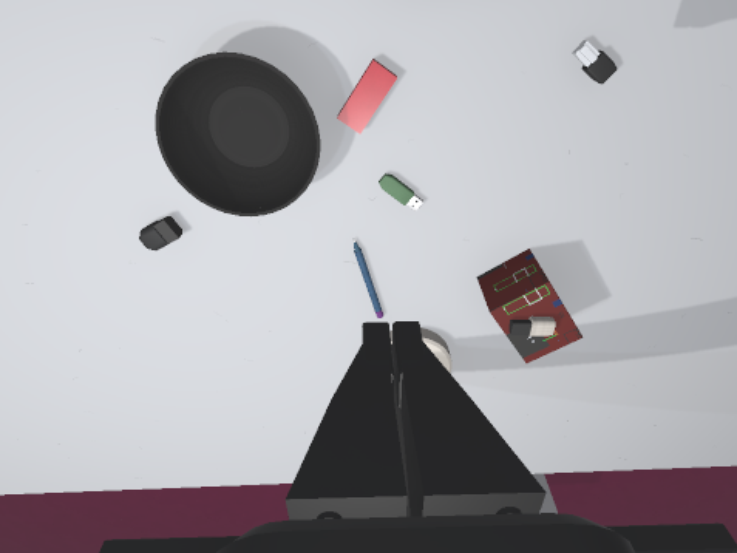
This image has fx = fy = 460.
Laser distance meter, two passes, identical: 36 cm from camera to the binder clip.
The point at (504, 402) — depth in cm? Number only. 57.1
